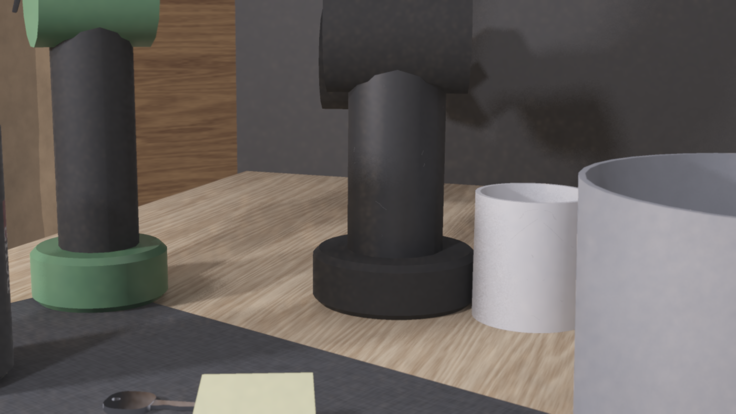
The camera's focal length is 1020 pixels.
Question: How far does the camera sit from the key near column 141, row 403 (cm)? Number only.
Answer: 48.2

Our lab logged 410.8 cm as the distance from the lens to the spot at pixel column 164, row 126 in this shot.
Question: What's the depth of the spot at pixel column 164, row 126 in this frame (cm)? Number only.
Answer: 410.8

